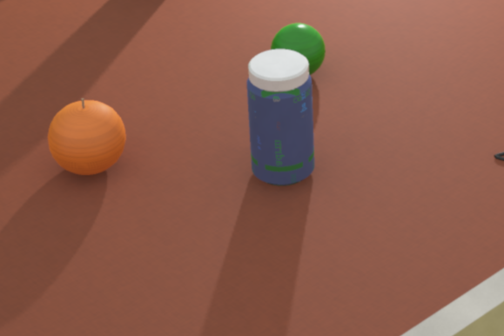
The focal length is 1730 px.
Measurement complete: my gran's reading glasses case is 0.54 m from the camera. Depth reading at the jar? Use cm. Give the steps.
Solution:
True size ~ 12.9 cm
Endpoints: (277, 50), (284, 184)
Size in pixels = sqrt((284 - 277)**2 + (184 - 50)**2) = 134 px
Depth = focal length * true size / size in pixels = 1730 * 12.9 / 134 = 166.5 cm
